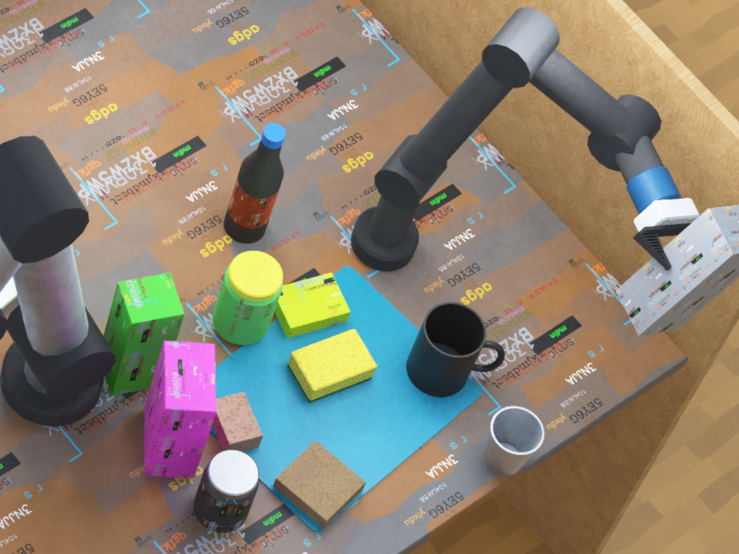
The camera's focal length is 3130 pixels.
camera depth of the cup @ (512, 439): 4.25 m
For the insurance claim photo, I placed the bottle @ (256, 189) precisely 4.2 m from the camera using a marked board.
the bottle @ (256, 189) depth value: 4.2 m
